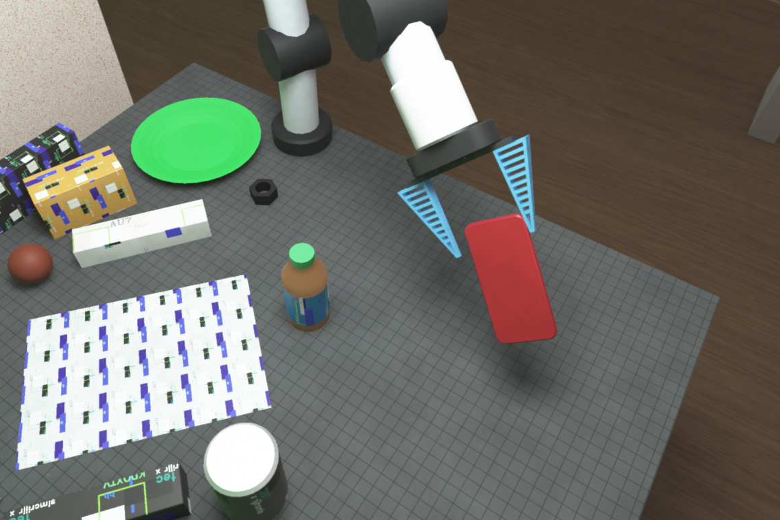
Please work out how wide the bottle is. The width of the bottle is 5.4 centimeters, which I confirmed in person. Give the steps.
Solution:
Actual size = 5.4 cm (your figure)
No estimate is needed, so the answer is 5.4 cm.
